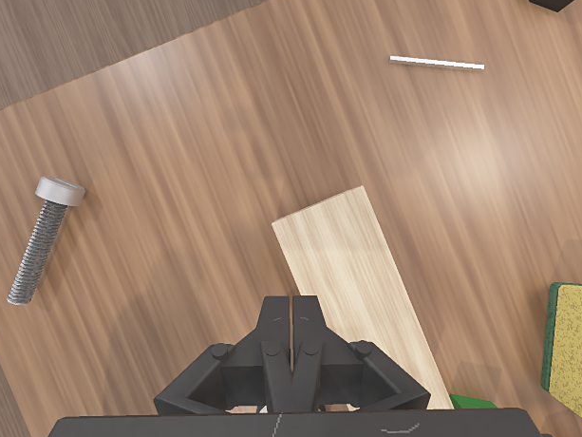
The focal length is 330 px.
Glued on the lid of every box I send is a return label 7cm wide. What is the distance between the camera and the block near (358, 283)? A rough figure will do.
17cm
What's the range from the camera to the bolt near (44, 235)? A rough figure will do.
19cm
